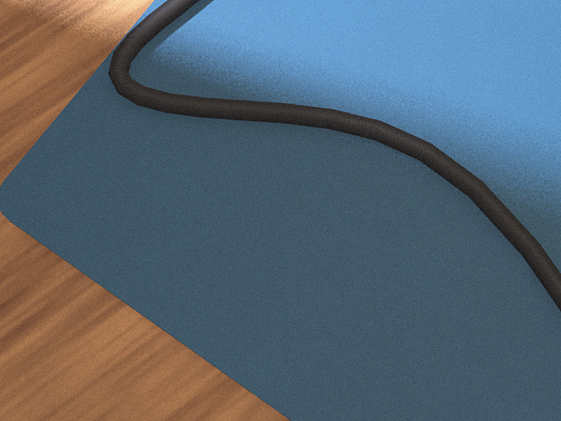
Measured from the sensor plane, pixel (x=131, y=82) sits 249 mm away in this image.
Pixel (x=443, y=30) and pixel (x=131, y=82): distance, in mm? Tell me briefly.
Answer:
73 mm
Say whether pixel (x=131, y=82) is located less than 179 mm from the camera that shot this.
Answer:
No.
